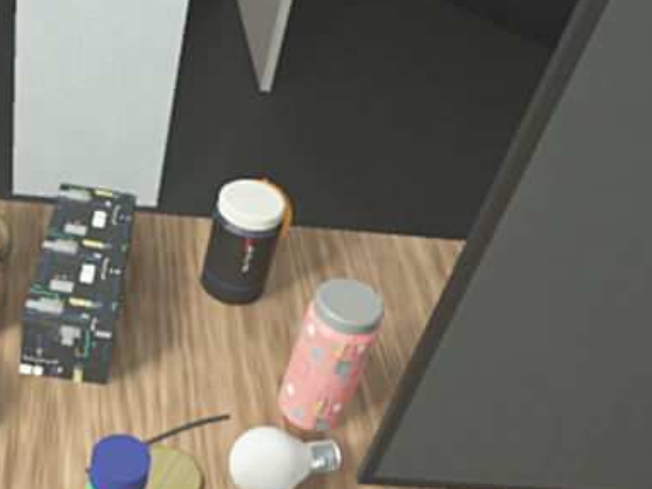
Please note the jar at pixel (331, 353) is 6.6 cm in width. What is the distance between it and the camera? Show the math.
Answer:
True span ≈ 6.6 cm (from the question)
Edge pixels: (298, 341), (362, 368)
Span in the image = sqrt((362 - 298)^2 + (368 - 341)^2) = 69 px
Focal length ≈ 880 px
Distance from the camera = focal length * true span / span in the image = 880 * 6.6 / 69 = 84.2 cm
